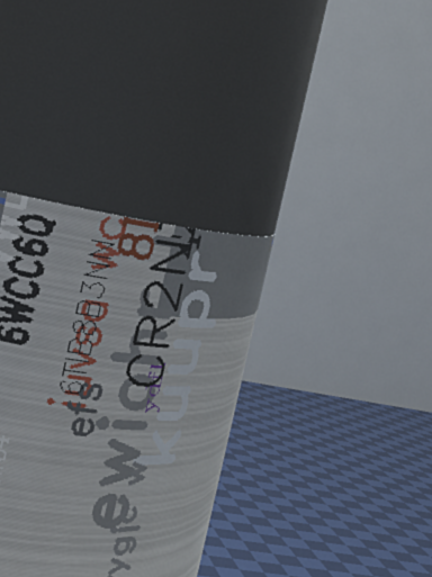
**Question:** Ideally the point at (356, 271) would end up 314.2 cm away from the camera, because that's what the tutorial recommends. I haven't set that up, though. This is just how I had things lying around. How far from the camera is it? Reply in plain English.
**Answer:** The depth of the point at (356, 271) is 286.9 cm.

